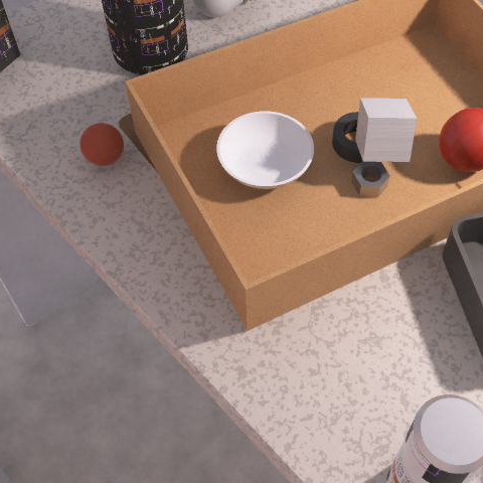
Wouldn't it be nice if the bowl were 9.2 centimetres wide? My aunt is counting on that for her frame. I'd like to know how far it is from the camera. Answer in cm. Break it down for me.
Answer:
Real size: about 8.9 cm
Edges: (235, 119), (295, 178)
Apparent size = sqrt((295 - 235)^2 + (178 - 119)^2) = 84 px
Focal length: about 760 px
Distance from the camera = focal length * real size / apparent size = 760 * 8.9 / 84 = 80.5 cm
